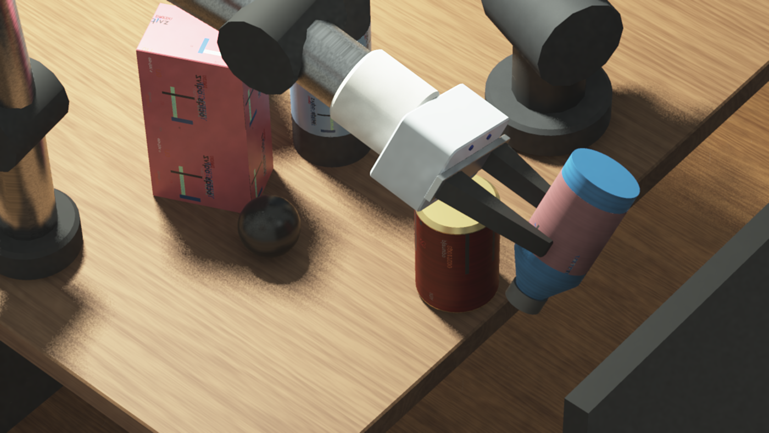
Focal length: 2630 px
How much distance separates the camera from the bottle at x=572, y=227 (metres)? 1.91 meters
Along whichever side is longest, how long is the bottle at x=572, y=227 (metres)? 0.13 meters
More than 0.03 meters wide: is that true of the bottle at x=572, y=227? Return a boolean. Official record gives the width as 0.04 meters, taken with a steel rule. true
